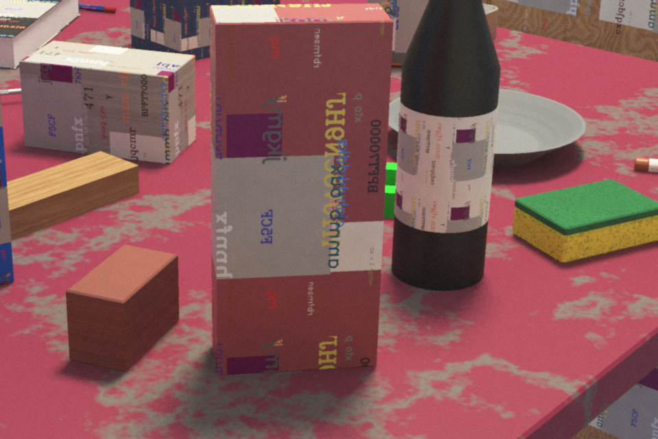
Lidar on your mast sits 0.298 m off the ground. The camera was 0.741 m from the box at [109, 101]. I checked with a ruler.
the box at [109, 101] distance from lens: 0.741 m
